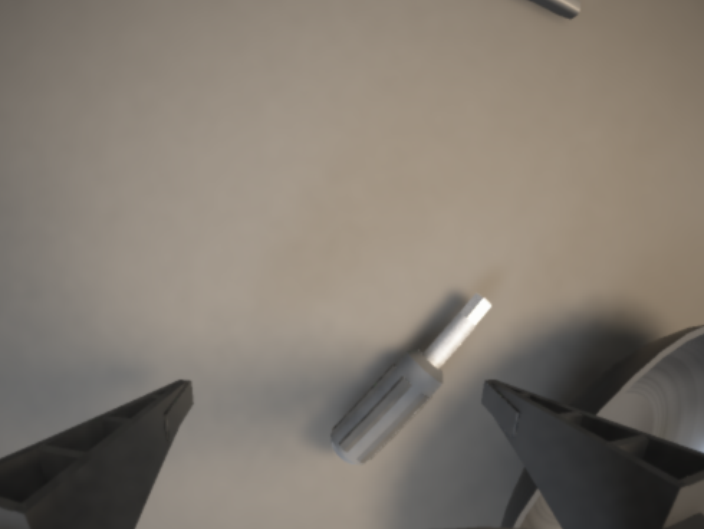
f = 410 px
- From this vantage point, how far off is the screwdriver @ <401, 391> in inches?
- 5.6 inches.
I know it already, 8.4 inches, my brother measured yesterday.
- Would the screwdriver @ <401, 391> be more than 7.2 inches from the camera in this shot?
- Yep.
